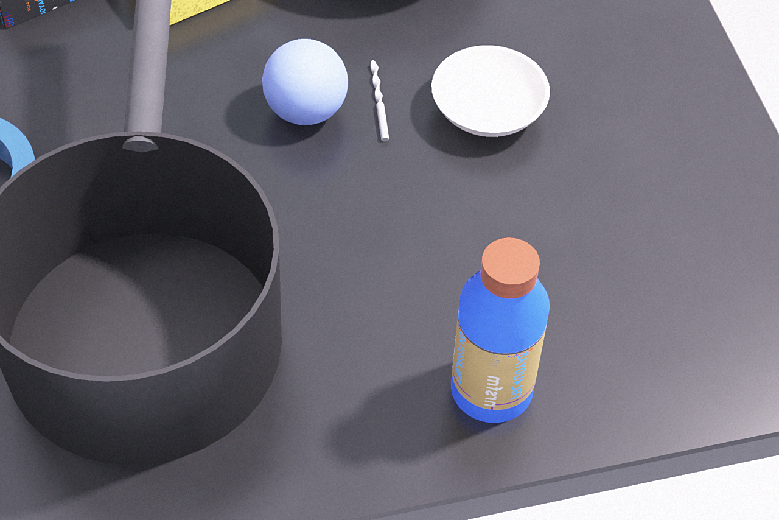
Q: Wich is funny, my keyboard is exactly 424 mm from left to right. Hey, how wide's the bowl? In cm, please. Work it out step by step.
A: Depth: about 95.3 cm
Edges: (432, 91), (549, 91)
Span in pixels = 549 - 432 = 117 px
Focal length: about 1420 px
Real span = depth * span in pixels / focal length = 95.3 * 117 / 1420 = 7.9 cm
